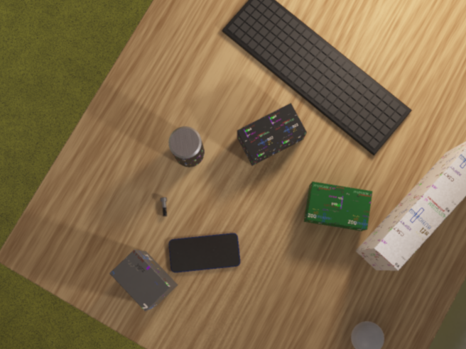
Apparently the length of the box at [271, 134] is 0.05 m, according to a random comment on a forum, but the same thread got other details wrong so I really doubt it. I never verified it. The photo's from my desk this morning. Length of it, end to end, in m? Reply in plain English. 0.13 m.
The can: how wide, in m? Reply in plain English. Approximately 0.06 m.
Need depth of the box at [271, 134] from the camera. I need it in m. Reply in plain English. Depth: 1.34 m.
